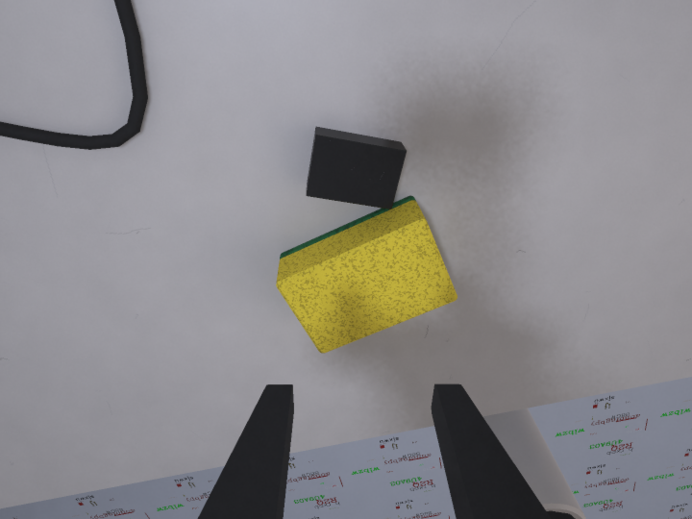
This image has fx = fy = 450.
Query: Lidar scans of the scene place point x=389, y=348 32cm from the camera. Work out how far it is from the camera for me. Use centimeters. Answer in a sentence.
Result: Relative to the camera, point x=389, y=348 sits at a depth of 32cm.
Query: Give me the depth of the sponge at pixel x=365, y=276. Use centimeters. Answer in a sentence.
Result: Along the camera's viewing axis, the sponge at pixel x=365, y=276 is 24.6cm out.
